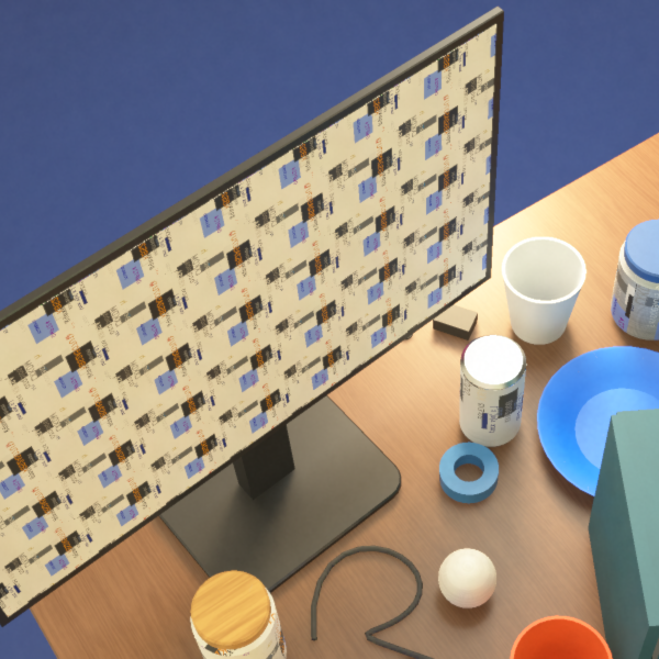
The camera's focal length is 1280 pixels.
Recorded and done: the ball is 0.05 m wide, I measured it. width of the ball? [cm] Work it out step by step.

Physical size ≈ 5.0 cm (from the question)
No estimate is needed, so the answer is 5.0 cm.
